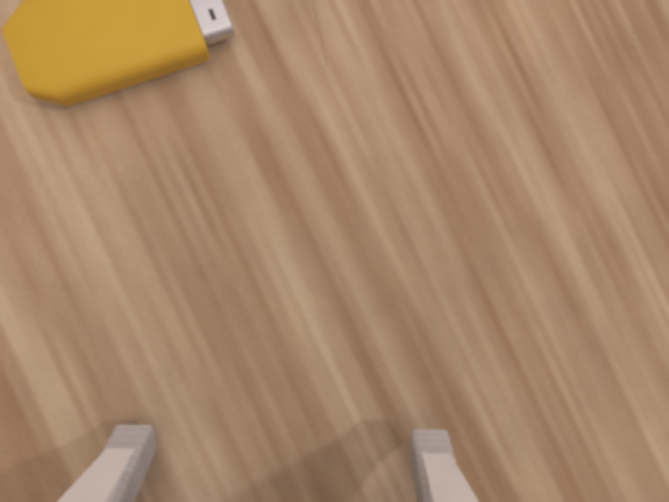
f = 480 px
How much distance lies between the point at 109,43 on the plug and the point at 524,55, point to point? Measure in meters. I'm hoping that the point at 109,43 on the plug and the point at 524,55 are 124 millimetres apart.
Around 0.1 m, point to point.
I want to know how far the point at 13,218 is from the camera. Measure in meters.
The depth is 0.108 m.
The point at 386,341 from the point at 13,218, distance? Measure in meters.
Close to 0.09 m.
